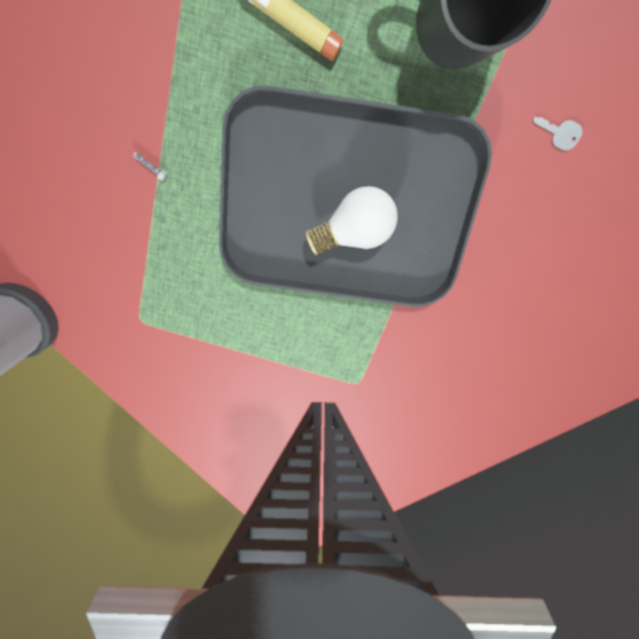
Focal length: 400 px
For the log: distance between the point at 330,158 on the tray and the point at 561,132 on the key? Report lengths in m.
Around 0.217 meters.

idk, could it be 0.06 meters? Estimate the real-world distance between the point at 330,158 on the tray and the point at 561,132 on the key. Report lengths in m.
Around 0.217 meters, point to point.

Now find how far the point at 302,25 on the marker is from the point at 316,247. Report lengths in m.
~0.183 meters

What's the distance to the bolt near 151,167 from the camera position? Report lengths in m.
About 0.395 meters from the camera.

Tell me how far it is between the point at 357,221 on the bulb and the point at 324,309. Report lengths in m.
The distance is about 0.13 meters.

